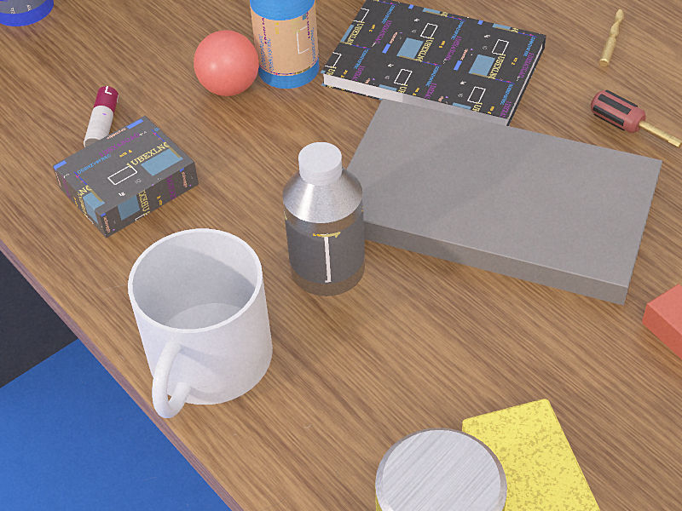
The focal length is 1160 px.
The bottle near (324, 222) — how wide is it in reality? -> 5.6 centimeters
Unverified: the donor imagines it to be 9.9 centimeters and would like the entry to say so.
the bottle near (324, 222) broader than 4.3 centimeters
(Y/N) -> Y
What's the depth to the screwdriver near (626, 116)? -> 96.4 centimeters
